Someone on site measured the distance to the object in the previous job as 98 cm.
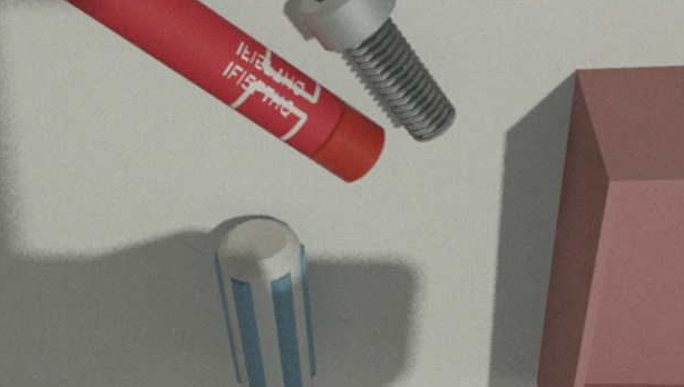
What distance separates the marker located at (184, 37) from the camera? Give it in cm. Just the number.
18

